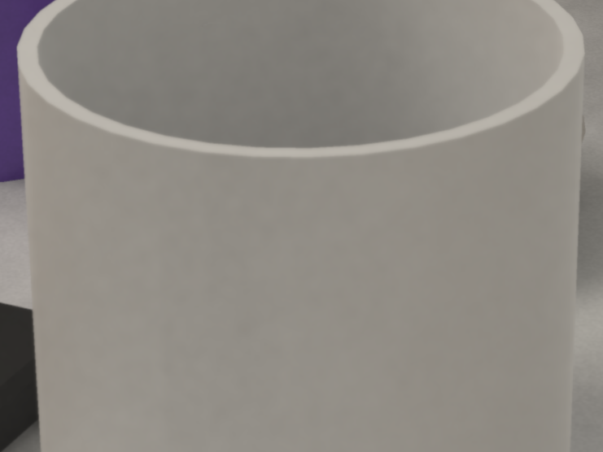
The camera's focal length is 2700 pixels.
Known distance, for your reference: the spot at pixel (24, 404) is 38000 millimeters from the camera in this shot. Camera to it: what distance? 38000 millimeters can't be right. It looks like about 455 millimeters.
